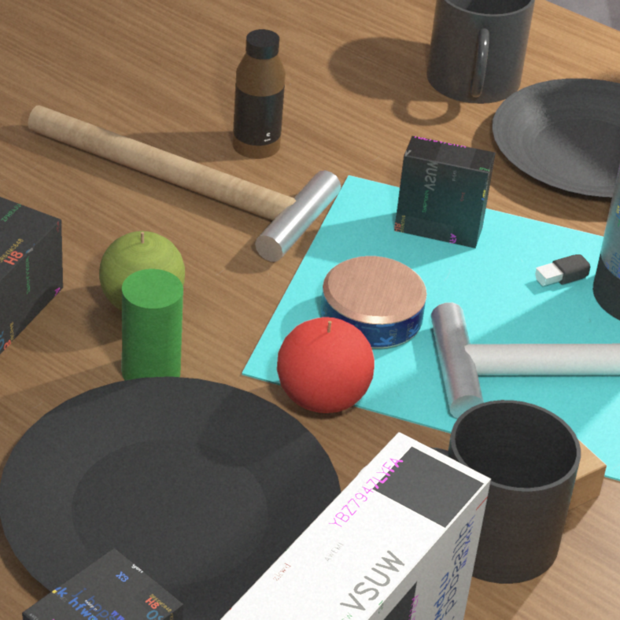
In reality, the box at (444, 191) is 0.07 m wide.
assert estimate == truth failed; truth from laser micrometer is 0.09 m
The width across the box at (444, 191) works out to 0.09 m.
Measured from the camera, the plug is 1.88 m away.
